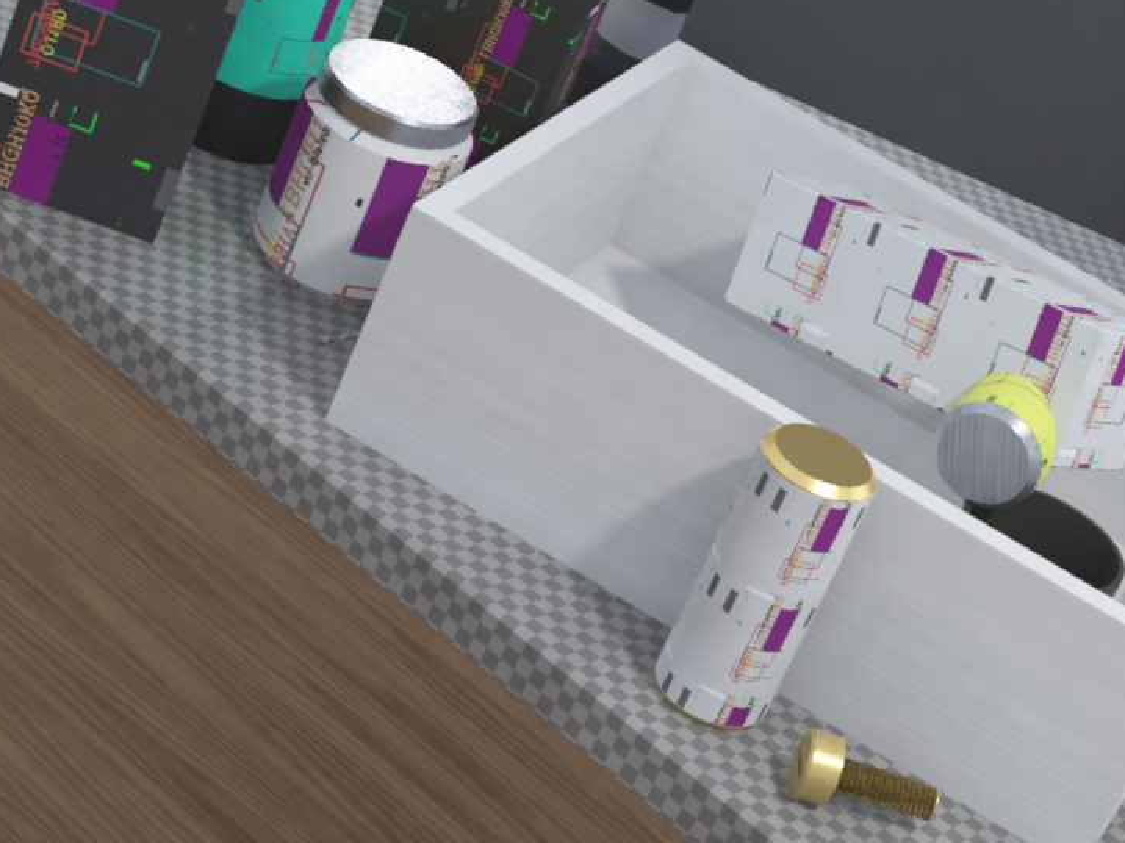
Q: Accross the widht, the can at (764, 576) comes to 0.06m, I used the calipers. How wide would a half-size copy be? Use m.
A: 0.03m
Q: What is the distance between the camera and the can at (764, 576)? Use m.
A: 1.76m
